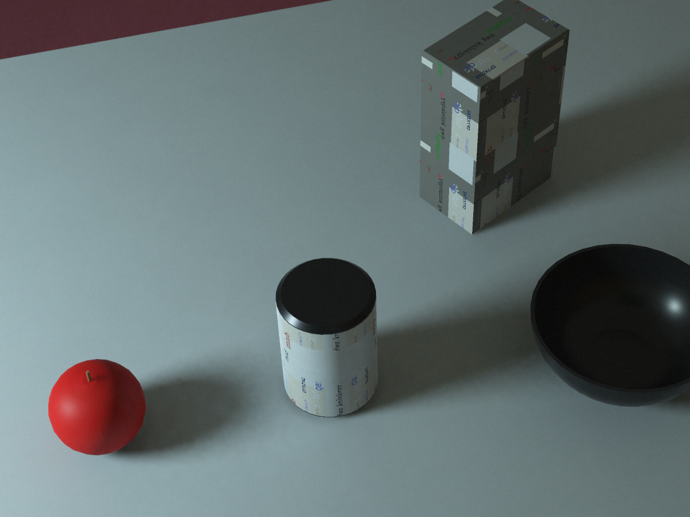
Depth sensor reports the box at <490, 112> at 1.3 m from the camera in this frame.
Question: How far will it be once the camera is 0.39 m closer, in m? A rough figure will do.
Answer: 0.91

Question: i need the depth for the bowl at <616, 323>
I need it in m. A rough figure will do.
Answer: 1.32

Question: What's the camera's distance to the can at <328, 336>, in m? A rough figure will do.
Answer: 1.17

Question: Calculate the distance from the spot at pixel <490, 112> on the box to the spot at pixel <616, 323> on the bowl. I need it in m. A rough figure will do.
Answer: 0.24

